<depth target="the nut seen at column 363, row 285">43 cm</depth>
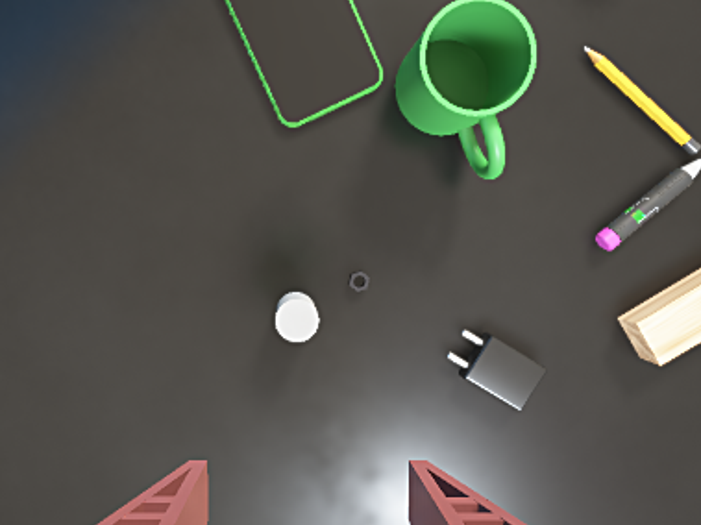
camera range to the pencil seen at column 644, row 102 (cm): 44.2
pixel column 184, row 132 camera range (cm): 41.5
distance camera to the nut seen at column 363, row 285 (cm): 43
